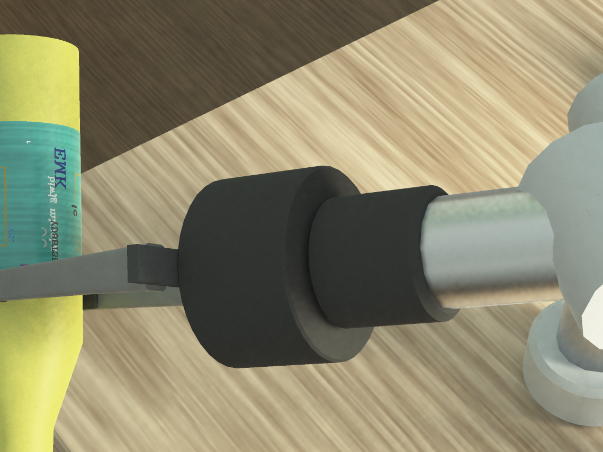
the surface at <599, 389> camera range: 82 cm
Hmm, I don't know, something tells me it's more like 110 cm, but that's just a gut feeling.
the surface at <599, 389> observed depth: 82 cm
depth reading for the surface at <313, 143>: 99 cm
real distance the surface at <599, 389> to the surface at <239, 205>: 32 cm
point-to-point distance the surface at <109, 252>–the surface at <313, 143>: 42 cm
